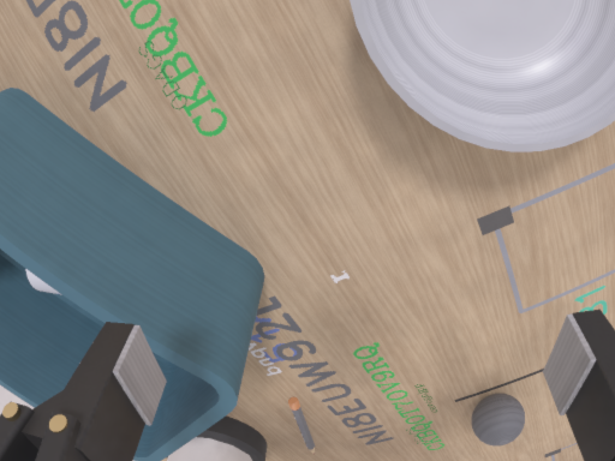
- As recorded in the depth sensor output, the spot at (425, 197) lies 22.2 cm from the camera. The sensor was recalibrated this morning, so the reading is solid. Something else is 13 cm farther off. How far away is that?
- 35.2 cm.
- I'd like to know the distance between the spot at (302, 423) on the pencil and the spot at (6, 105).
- 32.5 cm.
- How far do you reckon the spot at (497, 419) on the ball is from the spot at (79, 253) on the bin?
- 30.7 cm.
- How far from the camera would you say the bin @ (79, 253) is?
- 17 cm.
